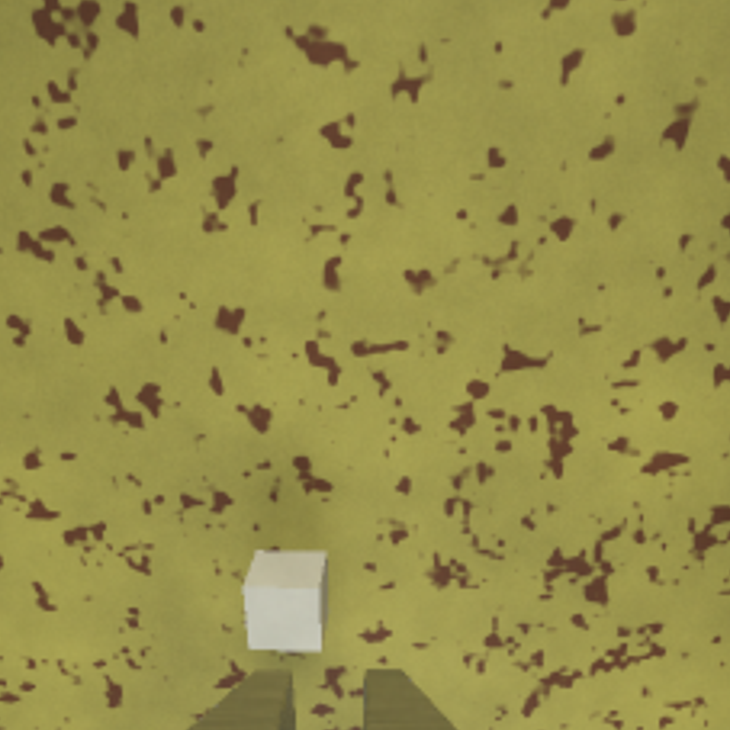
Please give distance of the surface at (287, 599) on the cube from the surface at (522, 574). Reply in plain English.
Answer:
Straight line: 6.6 cm.
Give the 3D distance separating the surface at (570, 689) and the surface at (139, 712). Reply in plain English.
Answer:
They're about 13.5 cm apart.
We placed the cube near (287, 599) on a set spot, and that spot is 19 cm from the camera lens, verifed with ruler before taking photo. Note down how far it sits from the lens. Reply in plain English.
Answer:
That's 19 cm.
